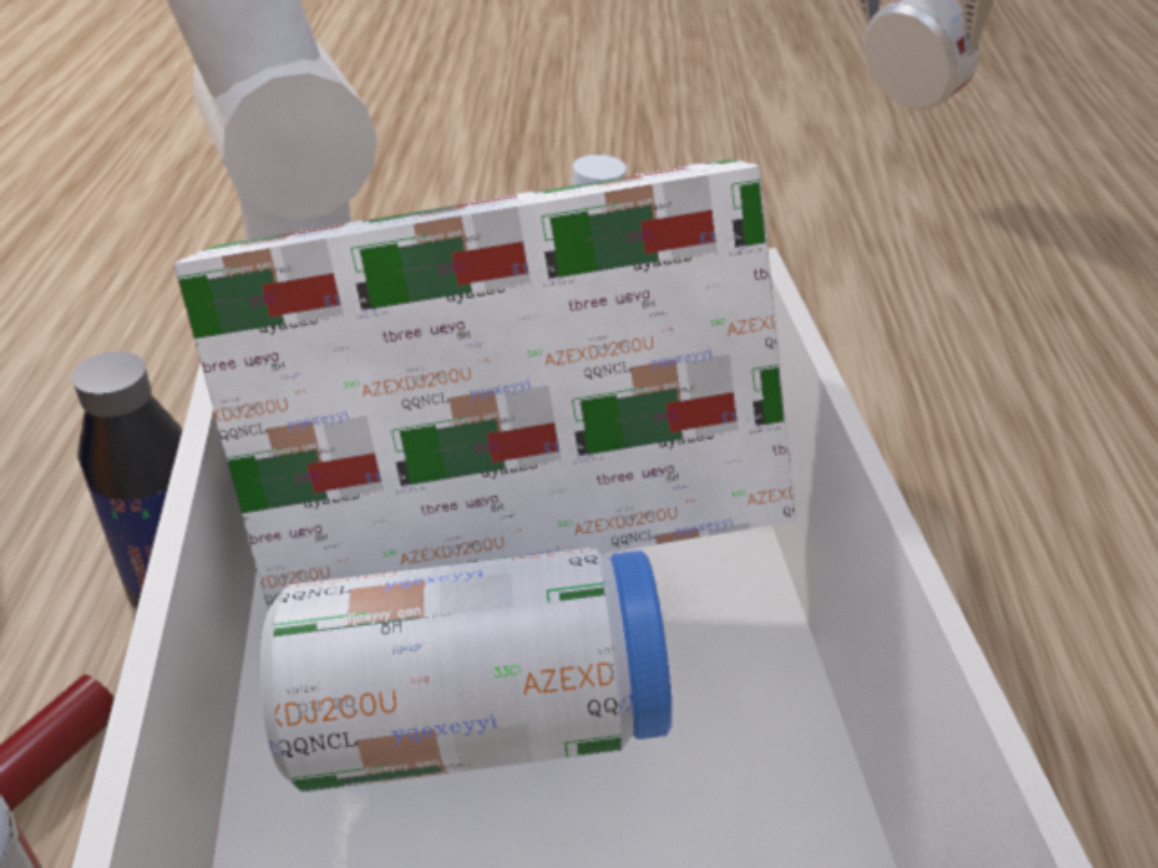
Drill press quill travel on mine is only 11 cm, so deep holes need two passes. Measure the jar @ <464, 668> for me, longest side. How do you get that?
Depth ~ 38.0 cm
Edge pixels: (262, 693), (664, 642)
Span in pixels = sqrt((664 - 262)**2 + (693 - 642)**2) = 405 px
Focal length ~ 1050 px
True span = depth * span in pixels / focal length = 38.0 * 405 / 1050 = 14.7 cm
